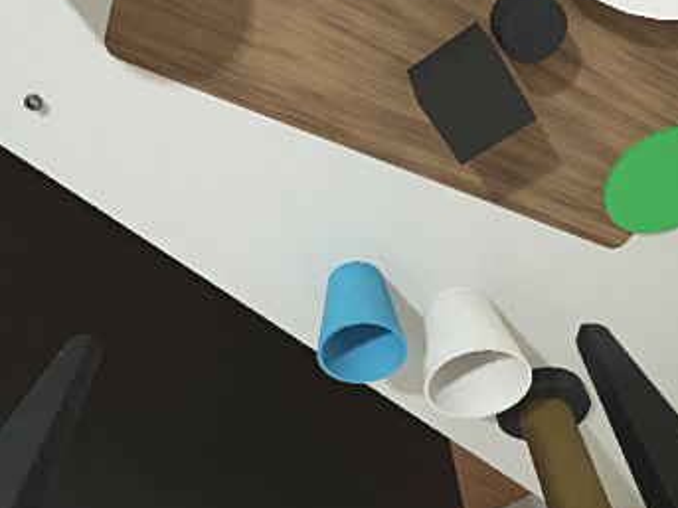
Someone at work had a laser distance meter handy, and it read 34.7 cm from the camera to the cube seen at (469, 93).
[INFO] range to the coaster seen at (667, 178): 44.4 cm
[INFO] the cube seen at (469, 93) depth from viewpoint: 34.7 cm
